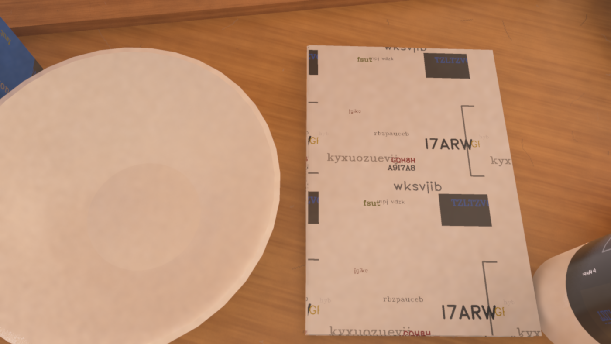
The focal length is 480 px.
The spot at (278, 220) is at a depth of 11.6 inches.
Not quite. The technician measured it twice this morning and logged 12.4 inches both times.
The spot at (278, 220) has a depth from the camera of 12.4 inches.
